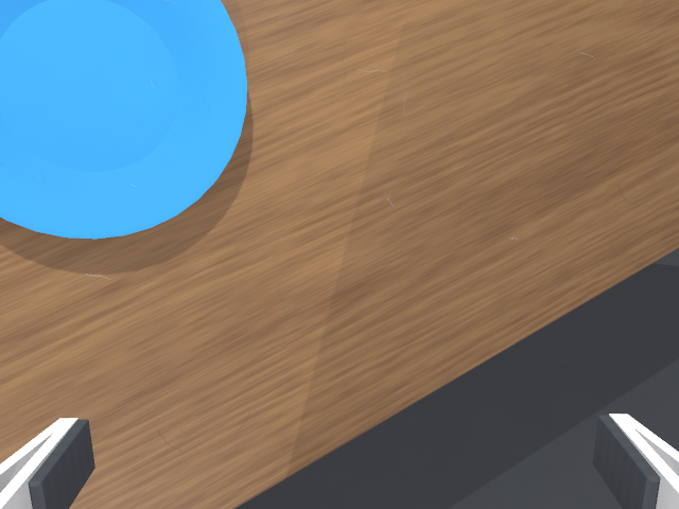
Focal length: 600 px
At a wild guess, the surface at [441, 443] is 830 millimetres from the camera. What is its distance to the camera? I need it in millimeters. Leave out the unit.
794
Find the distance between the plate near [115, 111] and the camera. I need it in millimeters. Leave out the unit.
353
